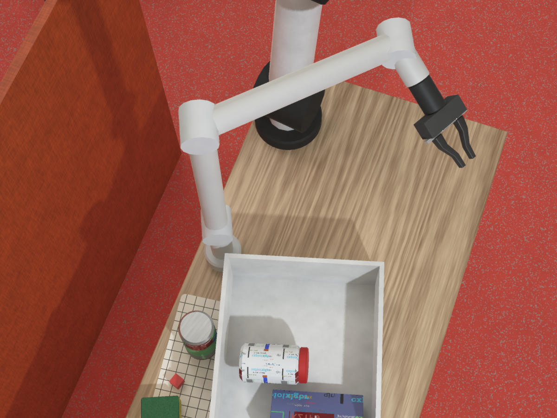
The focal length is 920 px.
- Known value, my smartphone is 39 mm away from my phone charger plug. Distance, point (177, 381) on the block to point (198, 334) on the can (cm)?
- 13 cm.
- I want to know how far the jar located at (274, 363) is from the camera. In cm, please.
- 166 cm.
